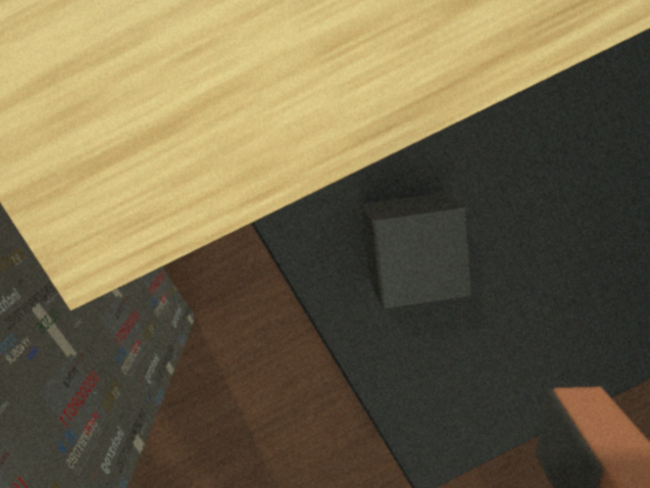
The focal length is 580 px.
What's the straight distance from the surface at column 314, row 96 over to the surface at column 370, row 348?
130 mm
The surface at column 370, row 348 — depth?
302 mm
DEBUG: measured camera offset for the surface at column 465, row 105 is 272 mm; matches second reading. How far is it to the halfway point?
136 mm
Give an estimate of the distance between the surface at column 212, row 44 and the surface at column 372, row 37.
71 mm
